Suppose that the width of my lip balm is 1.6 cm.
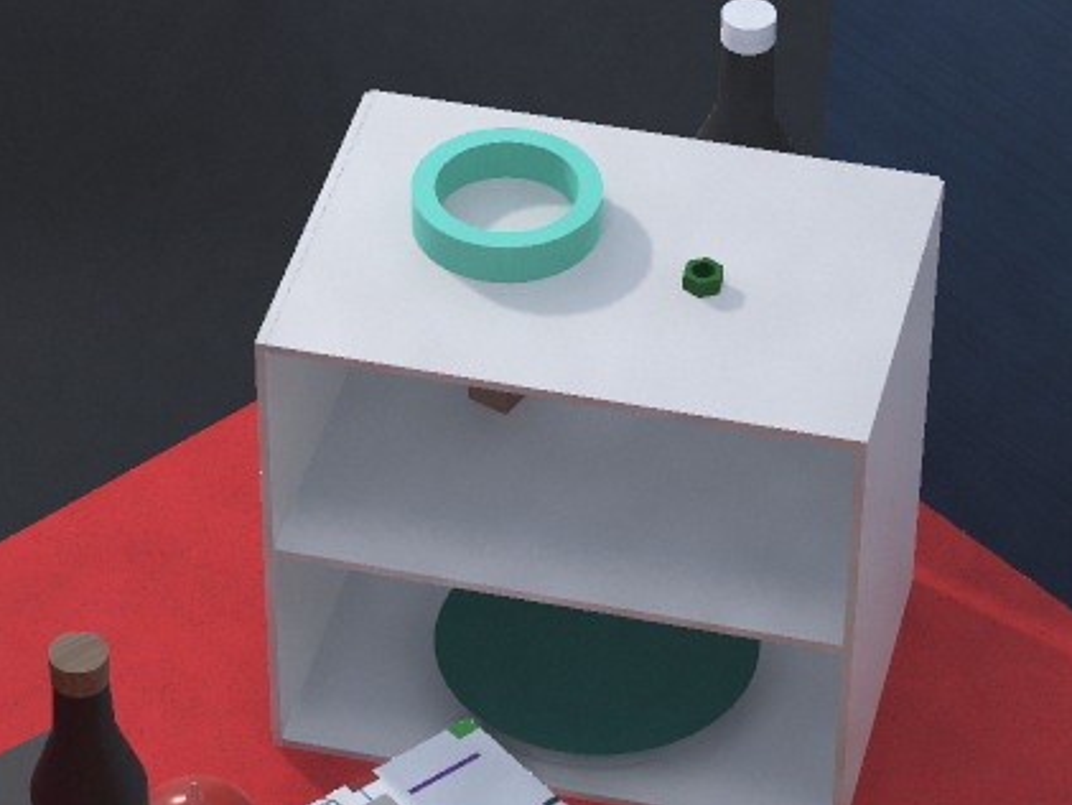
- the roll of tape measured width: 10 cm
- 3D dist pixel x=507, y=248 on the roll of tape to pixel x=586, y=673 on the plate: 31 cm
